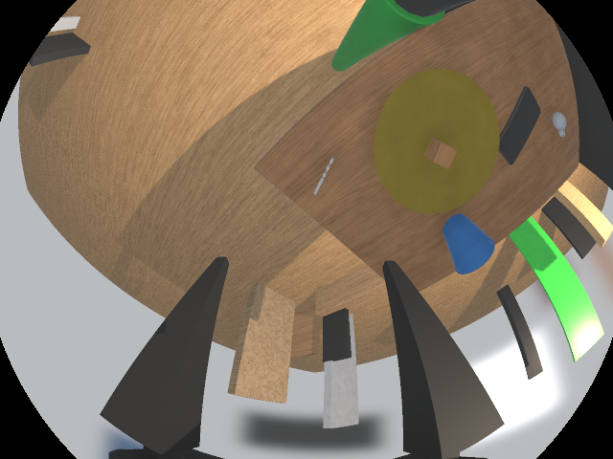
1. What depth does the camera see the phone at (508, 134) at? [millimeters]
189 mm
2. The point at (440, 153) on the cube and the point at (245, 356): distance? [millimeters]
1711 mm
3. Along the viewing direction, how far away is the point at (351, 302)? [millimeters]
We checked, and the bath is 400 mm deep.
1577 mm
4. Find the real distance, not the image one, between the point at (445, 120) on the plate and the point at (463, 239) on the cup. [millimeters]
192 mm
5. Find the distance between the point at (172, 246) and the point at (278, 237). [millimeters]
1100 mm
